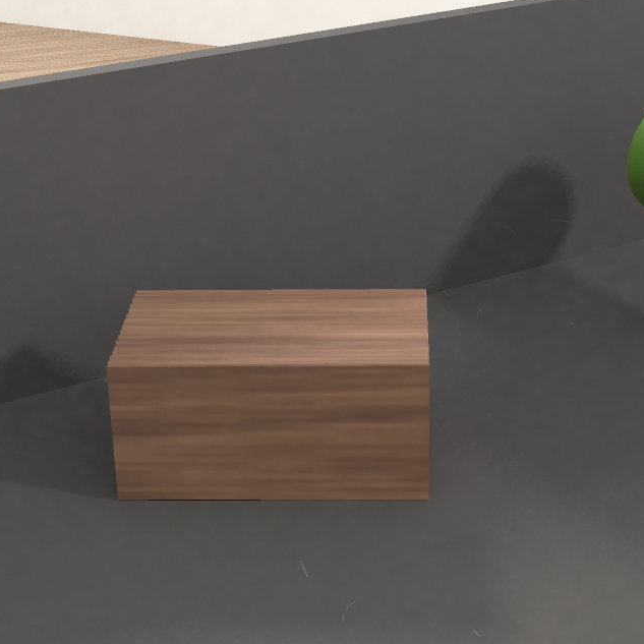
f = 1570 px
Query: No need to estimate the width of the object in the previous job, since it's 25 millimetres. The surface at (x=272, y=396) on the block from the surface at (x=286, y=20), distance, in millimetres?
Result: 3100 millimetres
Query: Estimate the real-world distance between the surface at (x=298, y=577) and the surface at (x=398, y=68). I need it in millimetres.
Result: 143 millimetres
